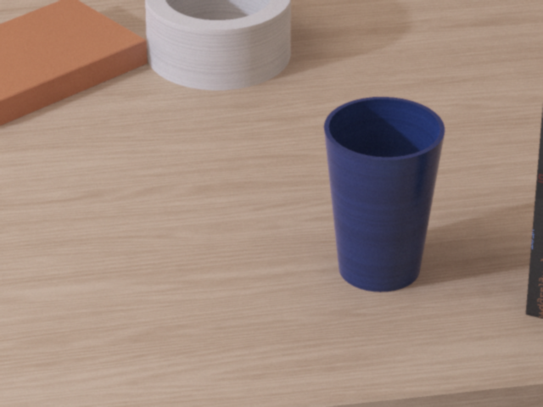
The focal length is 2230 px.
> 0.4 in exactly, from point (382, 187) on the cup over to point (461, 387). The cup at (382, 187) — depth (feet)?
About 4.3 feet
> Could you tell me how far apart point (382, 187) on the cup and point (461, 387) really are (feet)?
That 0.4 in doesn't fit this picture. I'd estimate 0.4 feet.
